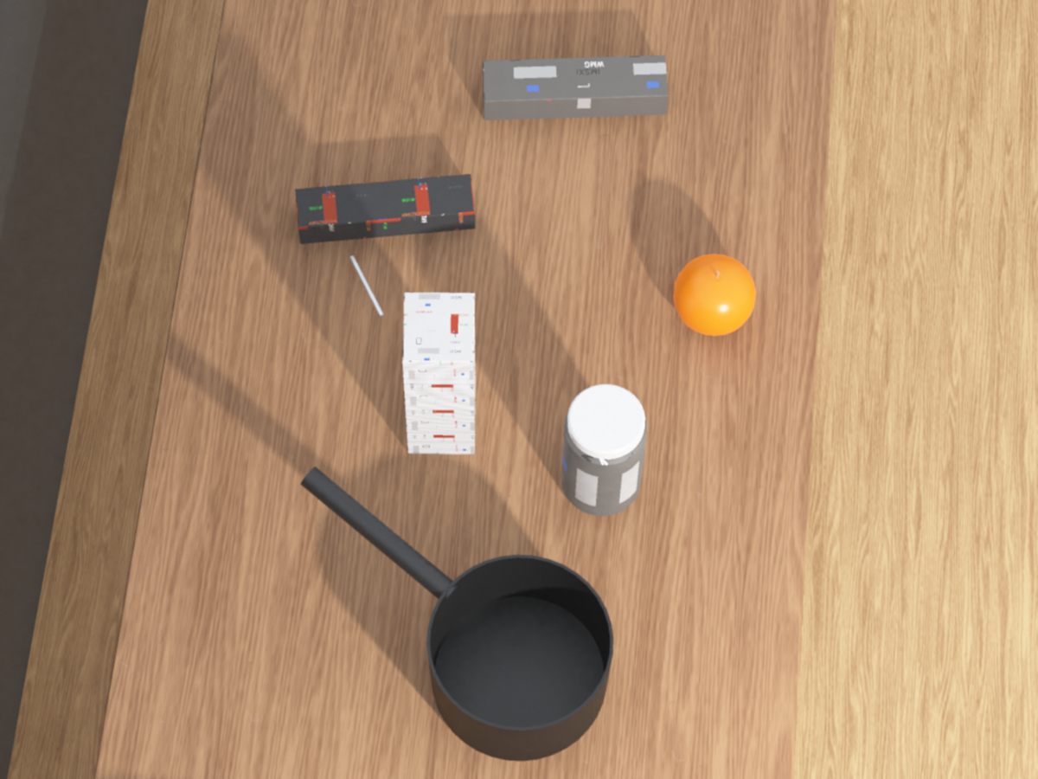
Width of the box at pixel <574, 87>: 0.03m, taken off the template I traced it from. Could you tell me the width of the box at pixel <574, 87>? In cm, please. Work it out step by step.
Actual size = 3.0 cm (as stated)
There's nothing to calculate: the width is 3.0 cm.
